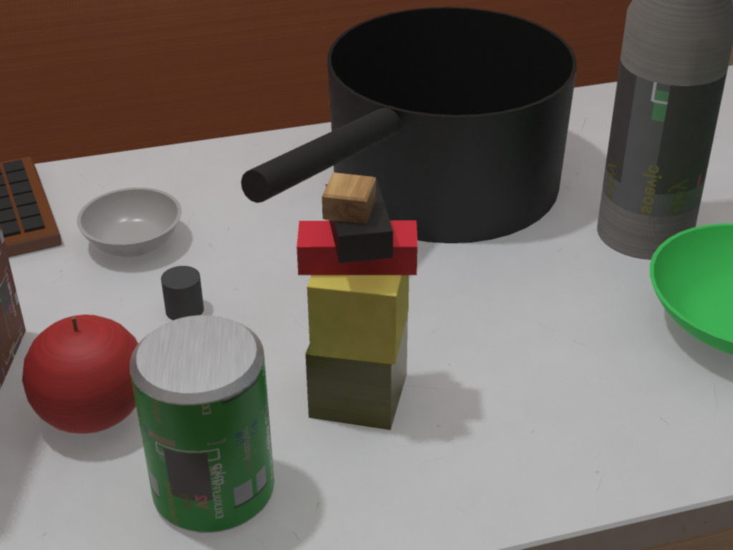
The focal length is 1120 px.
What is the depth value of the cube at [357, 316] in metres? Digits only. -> 0.675
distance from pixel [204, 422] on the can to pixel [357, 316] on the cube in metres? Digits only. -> 0.123
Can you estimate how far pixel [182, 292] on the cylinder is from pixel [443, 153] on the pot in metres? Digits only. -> 0.22
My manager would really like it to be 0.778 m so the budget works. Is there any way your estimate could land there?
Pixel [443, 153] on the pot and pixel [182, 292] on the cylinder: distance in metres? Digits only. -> 0.22
